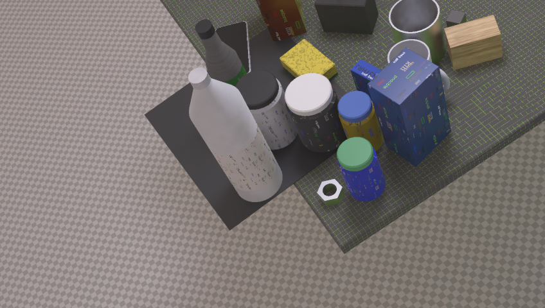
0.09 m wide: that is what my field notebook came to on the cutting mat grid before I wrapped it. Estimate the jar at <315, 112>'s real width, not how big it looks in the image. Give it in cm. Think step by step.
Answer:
Distance: about 137.0 cm
Opposite edges: (293, 123), (337, 103)
Span in pixels = sqrt((337 - 293)^2 + (123 - 103)^2) = 48 px
Focal length: about 810 px
True span = distance * span in pixels / focal length = 137.0 * 48 / 810 = 8.1 cm
